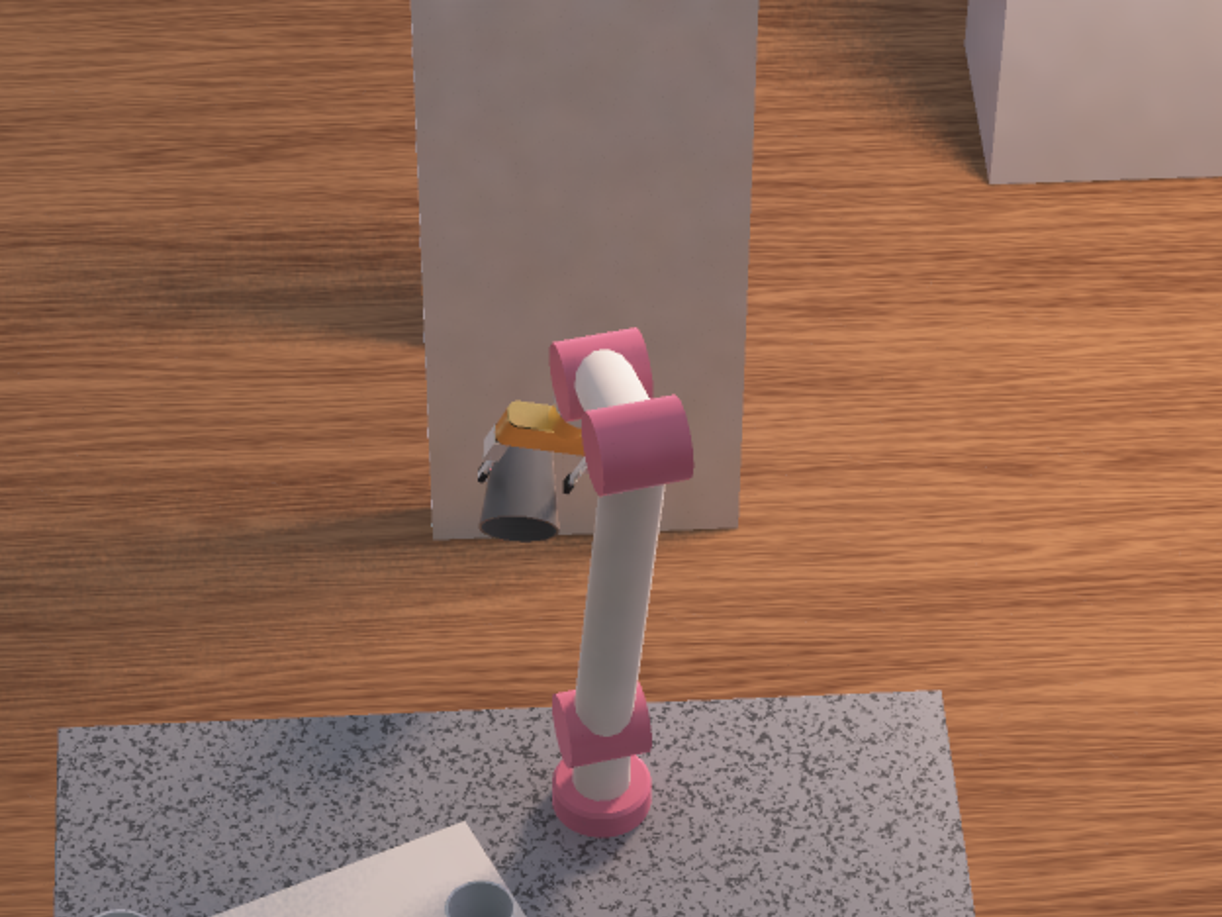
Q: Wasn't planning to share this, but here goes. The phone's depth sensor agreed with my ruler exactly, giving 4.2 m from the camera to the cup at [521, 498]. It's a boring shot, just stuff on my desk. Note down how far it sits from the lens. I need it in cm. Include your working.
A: Depth = 420.0 cm (from the question)
There's nothing to calculate: the depth is 420.0 cm.
